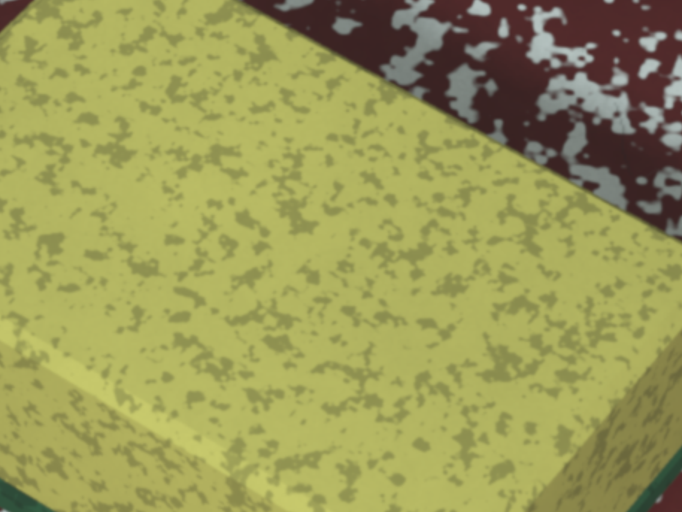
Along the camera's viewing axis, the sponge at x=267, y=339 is 23.1 in out.
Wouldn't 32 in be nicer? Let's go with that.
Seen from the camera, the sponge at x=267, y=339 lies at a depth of 23.1 in.
